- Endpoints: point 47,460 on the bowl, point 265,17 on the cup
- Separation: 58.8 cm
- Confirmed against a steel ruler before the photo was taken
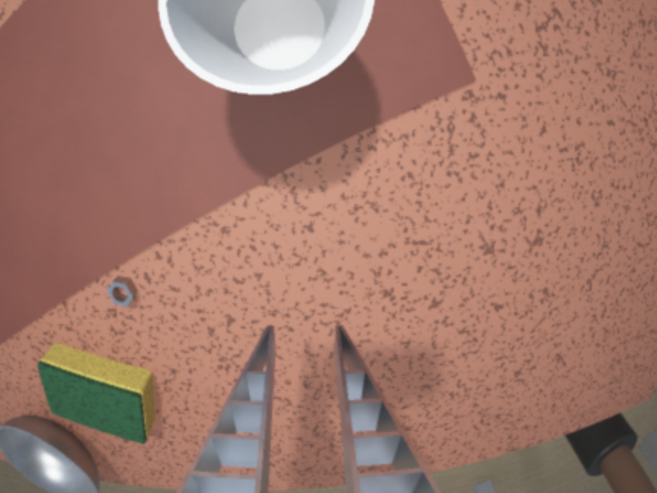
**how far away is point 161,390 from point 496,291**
32.5 cm

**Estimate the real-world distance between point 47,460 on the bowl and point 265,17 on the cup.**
58.8 cm

